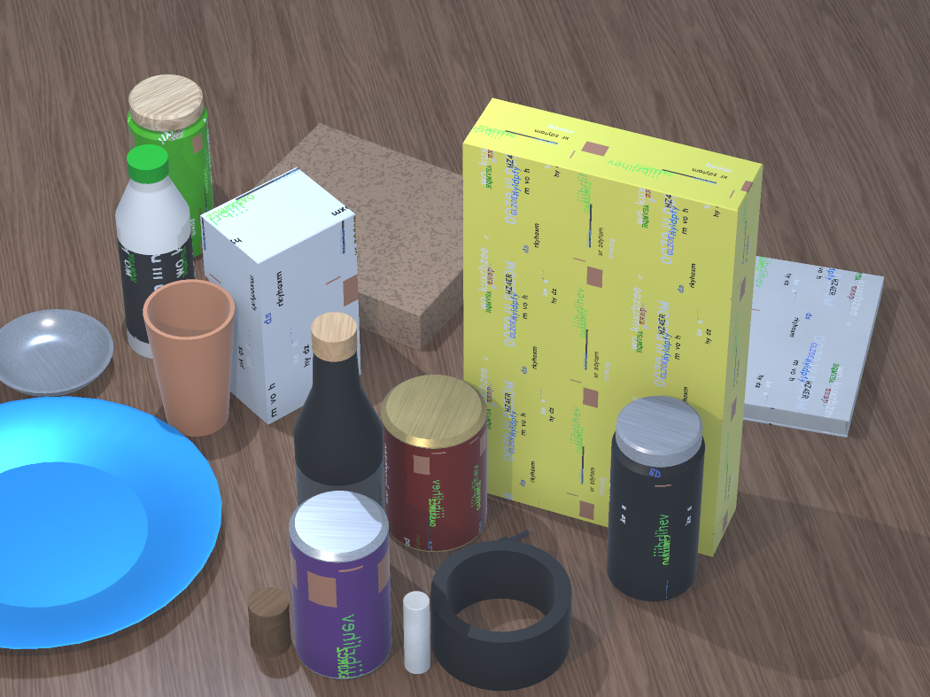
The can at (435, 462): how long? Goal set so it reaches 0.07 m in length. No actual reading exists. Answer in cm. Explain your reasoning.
Depth: about 217.1 cm
Edge pixels: (434, 375), (434, 551)
Apparent size = 551 - 375 = 176 px
Focal length: about 3090 px
Actual size = depth * apparent size / focal length = 217.1 * 176 / 3090 = 12.4 cm
